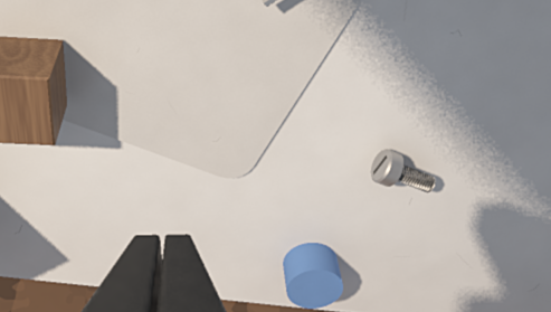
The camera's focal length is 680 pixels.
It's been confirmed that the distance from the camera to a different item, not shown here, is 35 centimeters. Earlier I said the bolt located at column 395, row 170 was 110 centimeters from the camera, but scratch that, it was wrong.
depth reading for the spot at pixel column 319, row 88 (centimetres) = 34.7
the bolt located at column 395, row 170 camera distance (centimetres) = 36.1
